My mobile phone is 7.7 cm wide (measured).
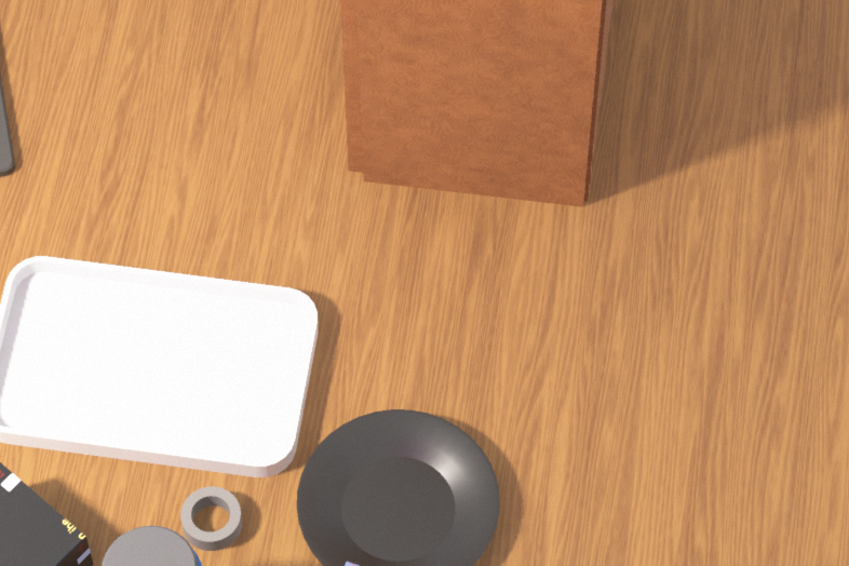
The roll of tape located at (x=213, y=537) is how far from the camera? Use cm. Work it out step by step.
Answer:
Actual size ≈ 4.8 cm
Edge pixels: (181, 523), (240, 514)
Size in the image = √((240 − 181)² + (523 − 514)²) = 60 px
Focal length ≈ 2870 px
Depth = focal length × actual size / size in the image = 2870 × 4.8 / 60 = 229.6 cm
